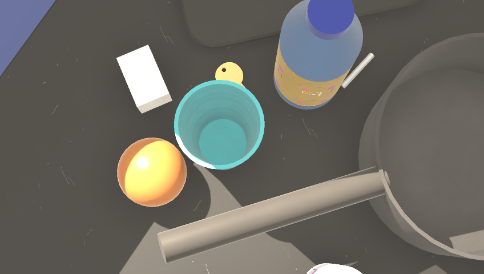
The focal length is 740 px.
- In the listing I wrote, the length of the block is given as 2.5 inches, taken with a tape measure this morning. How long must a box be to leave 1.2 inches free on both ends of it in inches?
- 4.9 inches.
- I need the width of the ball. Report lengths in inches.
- 2.7 inches.
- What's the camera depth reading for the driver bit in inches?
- 31.9 inches.
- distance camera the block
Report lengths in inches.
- 30.5 inches.
